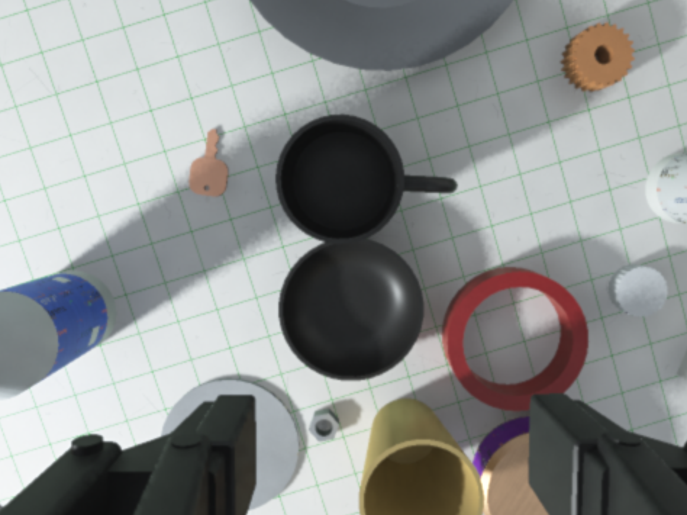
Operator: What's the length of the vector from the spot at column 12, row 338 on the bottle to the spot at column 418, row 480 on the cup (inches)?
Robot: 10.6
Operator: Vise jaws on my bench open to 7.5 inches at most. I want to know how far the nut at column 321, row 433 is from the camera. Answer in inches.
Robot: 16.4
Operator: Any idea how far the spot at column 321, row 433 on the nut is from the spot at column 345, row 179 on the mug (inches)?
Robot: 7.2
